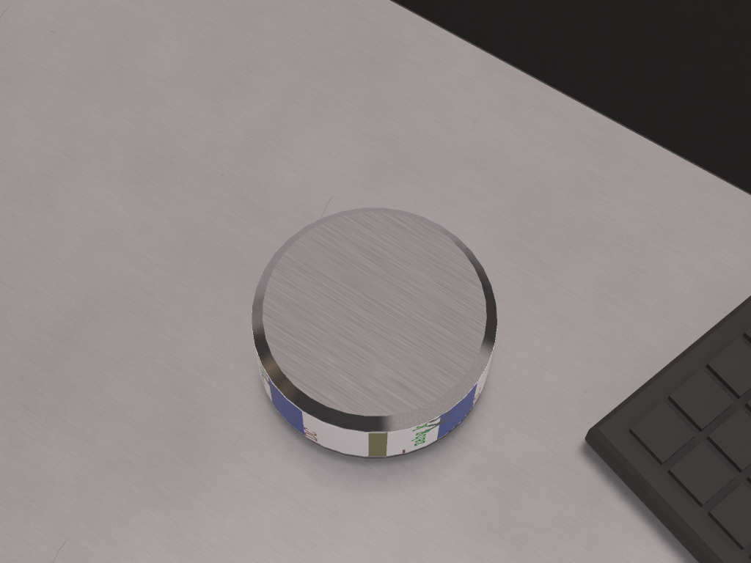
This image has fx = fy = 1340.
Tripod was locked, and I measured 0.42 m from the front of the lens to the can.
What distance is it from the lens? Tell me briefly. The depth is 0.42 m.
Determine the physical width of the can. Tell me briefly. 0.077 m wide.
